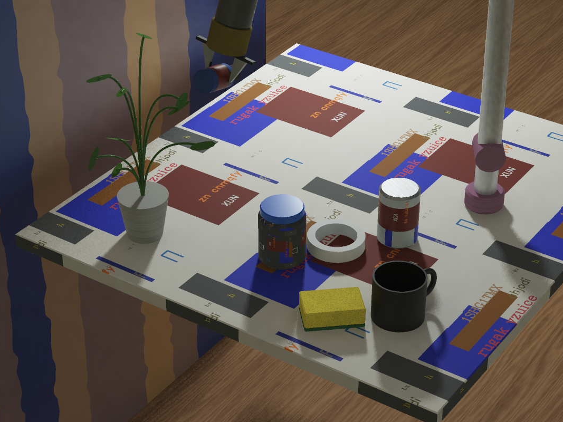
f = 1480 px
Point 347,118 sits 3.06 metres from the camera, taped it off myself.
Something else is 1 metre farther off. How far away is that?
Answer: 4.06 metres
